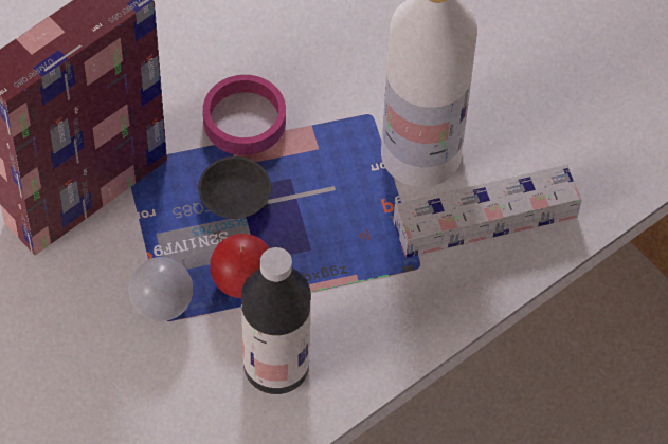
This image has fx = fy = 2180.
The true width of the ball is 0.06 metres.
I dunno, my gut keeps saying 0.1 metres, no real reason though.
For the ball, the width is 0.06 metres.
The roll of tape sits 2.43 metres from the camera.
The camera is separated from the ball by 2.24 metres.
